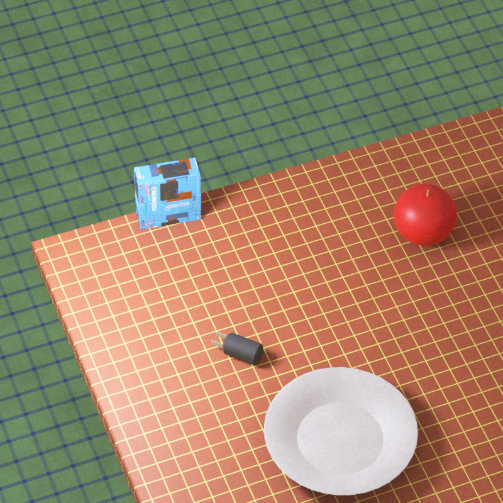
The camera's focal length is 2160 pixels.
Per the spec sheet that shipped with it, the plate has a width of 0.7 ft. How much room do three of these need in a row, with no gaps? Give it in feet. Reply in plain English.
That comes to 2.1 ft.
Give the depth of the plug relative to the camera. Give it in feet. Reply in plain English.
10.1 ft from the camera.
